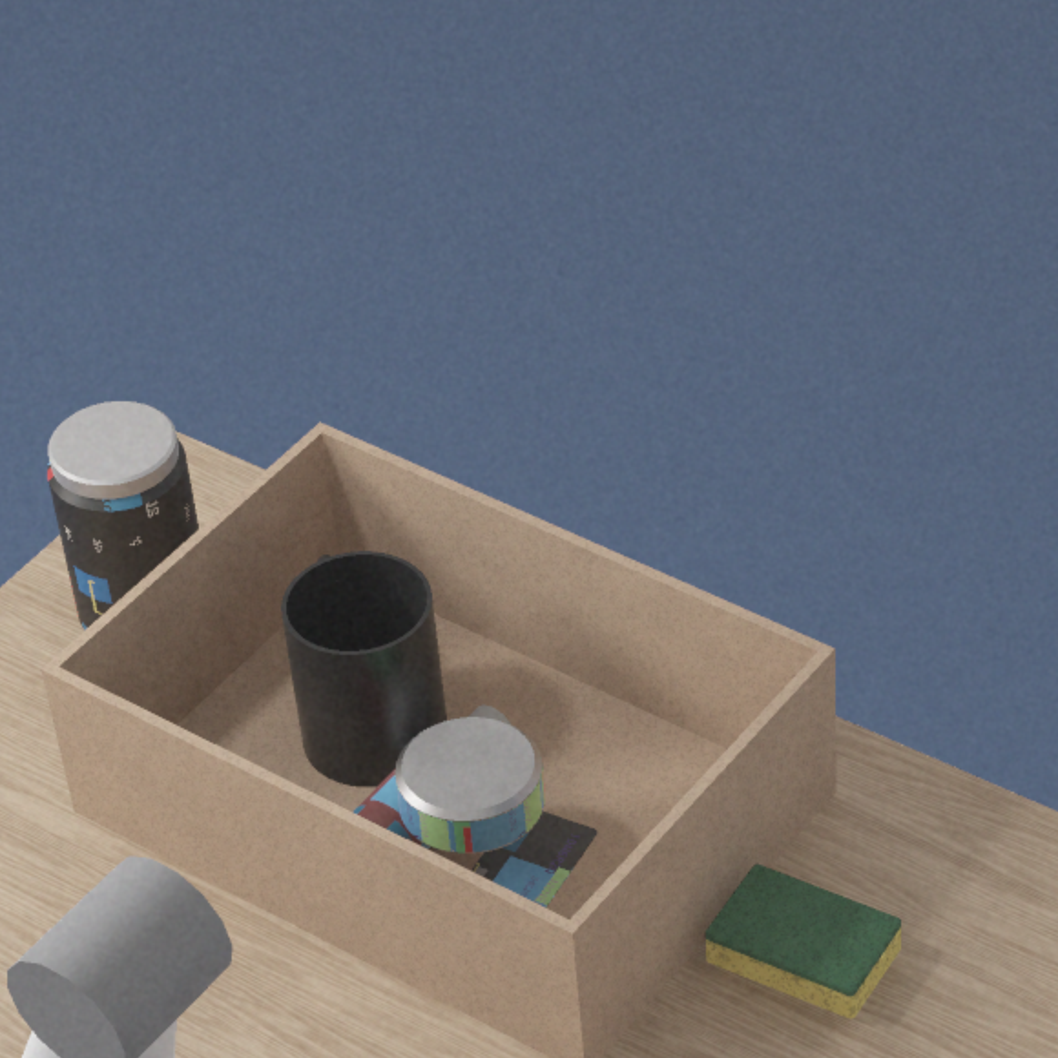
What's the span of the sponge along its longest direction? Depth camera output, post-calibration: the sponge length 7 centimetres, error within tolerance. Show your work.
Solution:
True size = 7.0 cm, as given
Answer: 7.0 cm
